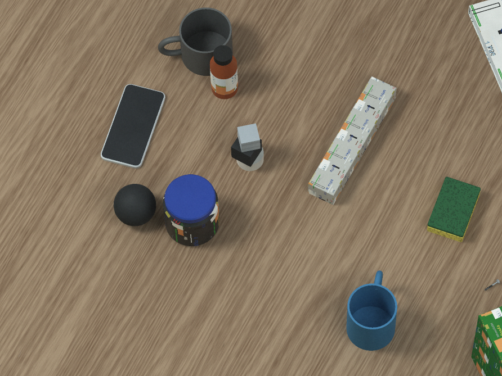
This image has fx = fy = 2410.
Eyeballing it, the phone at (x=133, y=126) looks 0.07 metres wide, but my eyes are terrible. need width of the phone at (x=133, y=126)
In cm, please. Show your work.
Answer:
Depth ≈ 385.6 cm
Edge pixels: (113, 119), (152, 133)
Size in the image = √((152 − 113)² + (133 − 119)²) = 41 px
Real size = depth × size in the image ÷ focal length = 385.6 × 41 ÷ 2410 = 6.6 cm
